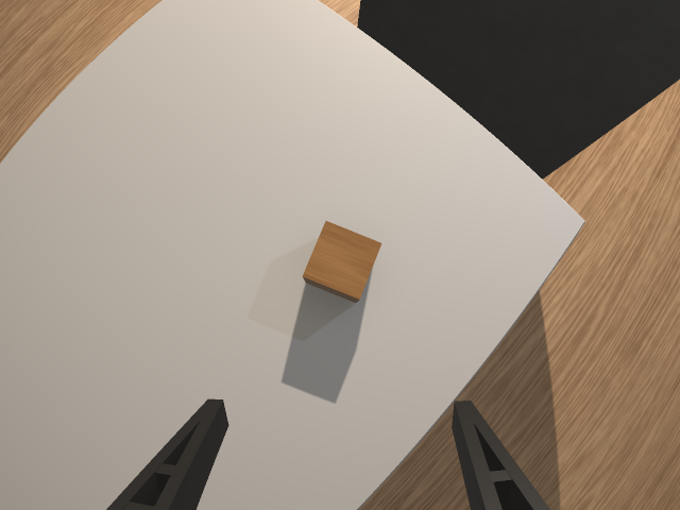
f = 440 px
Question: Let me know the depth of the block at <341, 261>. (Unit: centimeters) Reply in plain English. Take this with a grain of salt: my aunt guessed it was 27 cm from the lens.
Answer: In camera coordinates, the block at <341, 261> has a depth of 35.5 cm.

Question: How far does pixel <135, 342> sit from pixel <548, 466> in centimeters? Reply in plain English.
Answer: Measured point to point, pixel <548, 466> and pixel <135, 342> are 101.7 cm apart.

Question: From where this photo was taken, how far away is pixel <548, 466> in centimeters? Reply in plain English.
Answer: The distance between the lens and pixel <548, 466> is 94.3 cm.

